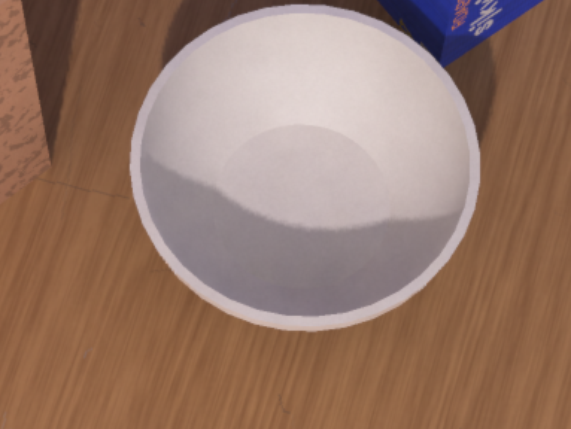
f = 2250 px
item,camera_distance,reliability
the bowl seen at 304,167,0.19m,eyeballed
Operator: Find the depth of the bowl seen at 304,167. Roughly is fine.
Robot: I'd estimate 0.71m.
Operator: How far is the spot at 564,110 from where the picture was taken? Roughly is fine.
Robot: About 0.72m from the camera.
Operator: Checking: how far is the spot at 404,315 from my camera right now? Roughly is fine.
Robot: 0.7m, roughly.
